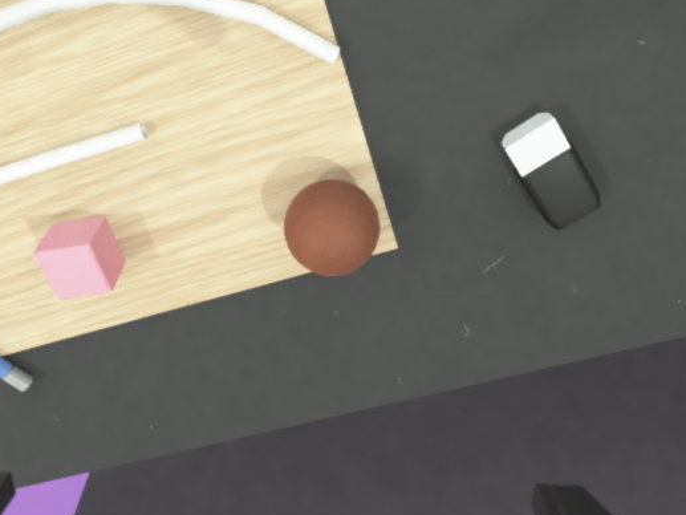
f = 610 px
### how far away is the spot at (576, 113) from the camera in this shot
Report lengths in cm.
27 cm

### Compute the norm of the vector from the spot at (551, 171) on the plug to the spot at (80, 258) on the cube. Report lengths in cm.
21 cm

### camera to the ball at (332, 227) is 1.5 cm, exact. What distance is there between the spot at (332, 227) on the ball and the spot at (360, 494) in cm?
49 cm

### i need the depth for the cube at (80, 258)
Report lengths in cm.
27 cm

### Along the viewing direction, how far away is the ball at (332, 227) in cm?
I think there's been a mix-up: it looks like 25 cm, not 1.5 cm.

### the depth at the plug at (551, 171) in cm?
27 cm

